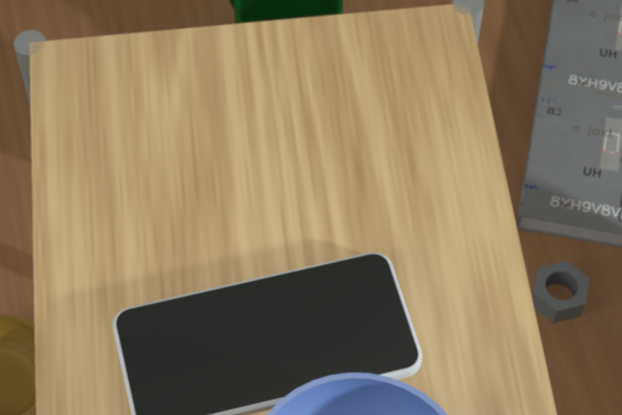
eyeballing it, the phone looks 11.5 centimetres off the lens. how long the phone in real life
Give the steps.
Depth ≈ 74.0 cm
Edge pixels: (123, 376), (406, 309)
Size in pixels = √((406 − 123)² + (376 − 309)²) = 291 px
Focal length ≈ 1460 px
Physical size = depth × size in pixels ÷ focal length = 74.0 × 291 ÷ 1460 = 14.7 cm
